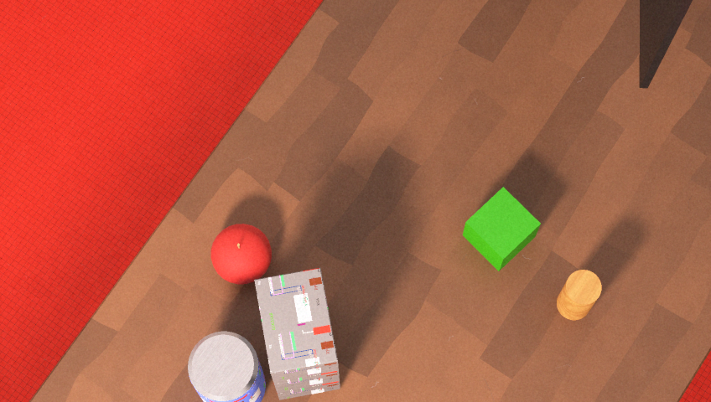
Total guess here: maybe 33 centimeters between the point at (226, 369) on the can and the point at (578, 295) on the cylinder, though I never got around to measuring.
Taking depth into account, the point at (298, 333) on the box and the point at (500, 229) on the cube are 26 centimeters apart.
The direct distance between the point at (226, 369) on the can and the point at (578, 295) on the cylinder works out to 35 centimeters.
